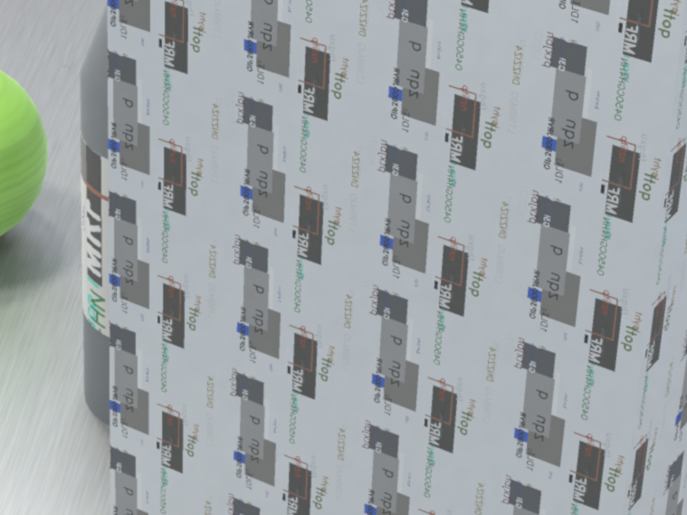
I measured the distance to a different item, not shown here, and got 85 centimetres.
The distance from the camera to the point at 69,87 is 119.1 centimetres.
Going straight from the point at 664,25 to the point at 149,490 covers 28.4 centimetres.
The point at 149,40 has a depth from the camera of 79 centimetres.
